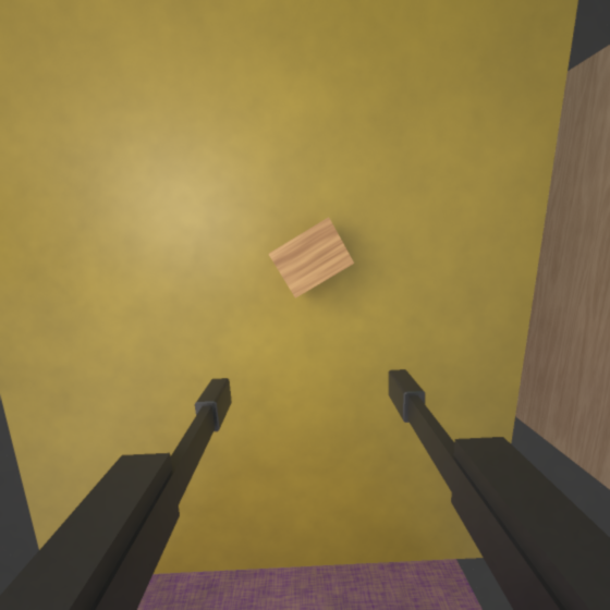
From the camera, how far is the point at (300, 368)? 31.1cm
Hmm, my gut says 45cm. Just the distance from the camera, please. 31.1cm
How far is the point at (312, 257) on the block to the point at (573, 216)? 59.9cm
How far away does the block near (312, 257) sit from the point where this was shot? 23.4cm
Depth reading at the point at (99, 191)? 26.8cm
